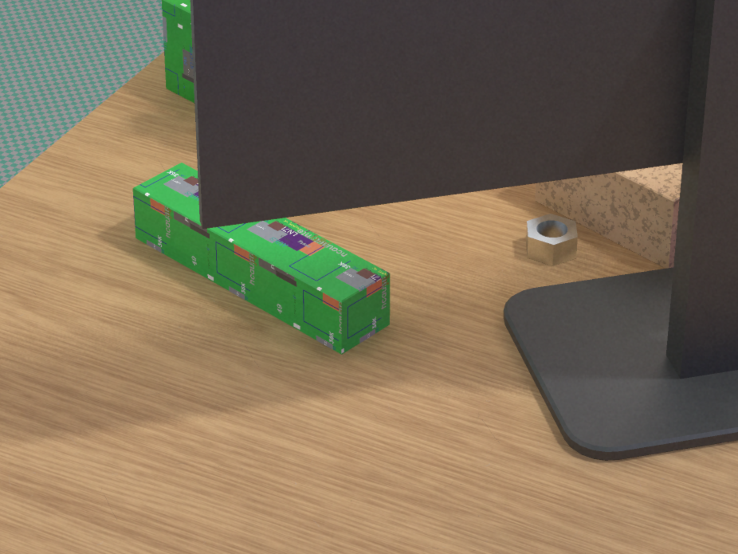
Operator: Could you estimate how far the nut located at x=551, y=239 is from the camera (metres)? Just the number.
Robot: 1.6
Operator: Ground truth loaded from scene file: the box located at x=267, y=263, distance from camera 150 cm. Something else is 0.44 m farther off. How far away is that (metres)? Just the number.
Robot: 1.94
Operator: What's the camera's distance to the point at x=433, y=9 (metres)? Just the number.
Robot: 1.3
